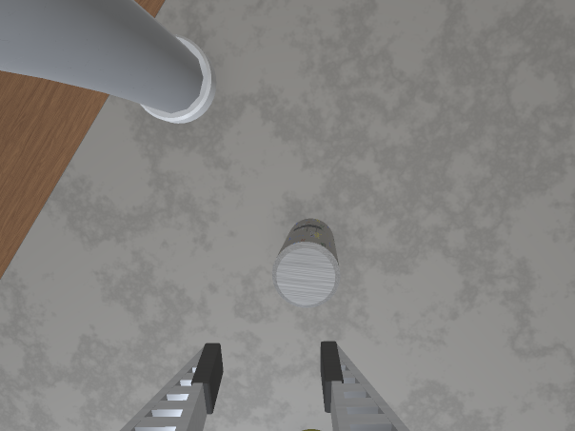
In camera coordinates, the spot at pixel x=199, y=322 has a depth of 41 centimetres.
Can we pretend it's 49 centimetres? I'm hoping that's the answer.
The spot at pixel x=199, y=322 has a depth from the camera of 41 centimetres.
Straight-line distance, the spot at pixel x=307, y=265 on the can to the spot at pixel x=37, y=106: 159 centimetres.
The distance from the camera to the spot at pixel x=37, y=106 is 135 centimetres.
